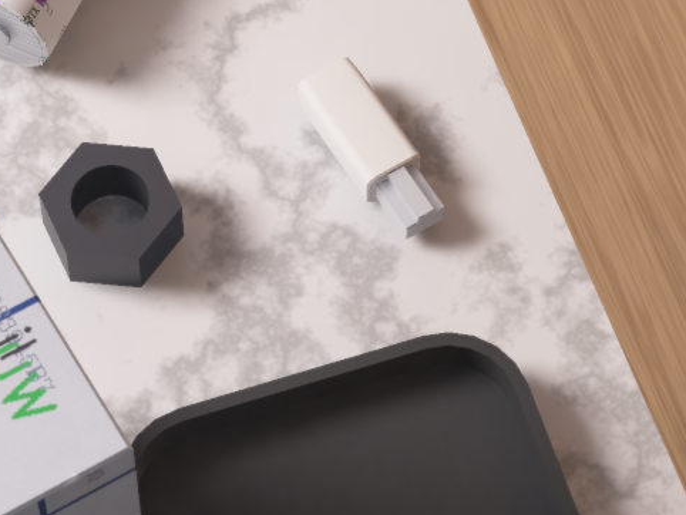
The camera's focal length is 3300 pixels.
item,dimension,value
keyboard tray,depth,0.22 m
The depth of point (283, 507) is 0.82 m.
